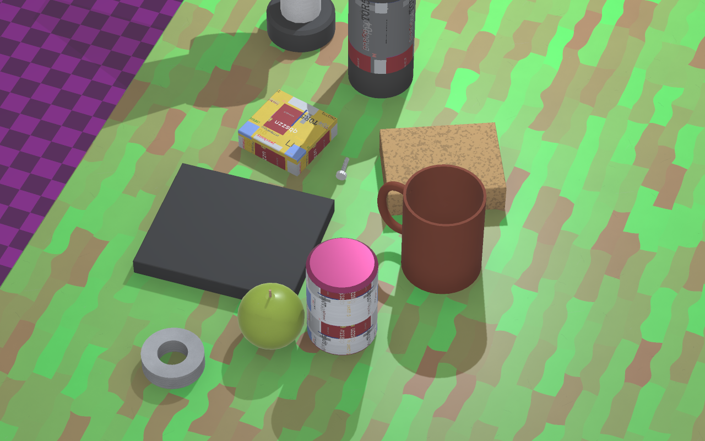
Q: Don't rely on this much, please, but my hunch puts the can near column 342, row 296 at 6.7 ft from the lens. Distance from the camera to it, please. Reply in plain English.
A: In camera coordinates, the can near column 342, row 296 has a depth of 7.4 ft.
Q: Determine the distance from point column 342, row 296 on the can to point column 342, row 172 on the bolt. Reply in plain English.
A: Taking depth into account, point column 342, row 296 on the can and point column 342, row 172 on the bolt are 0.9 ft apart.
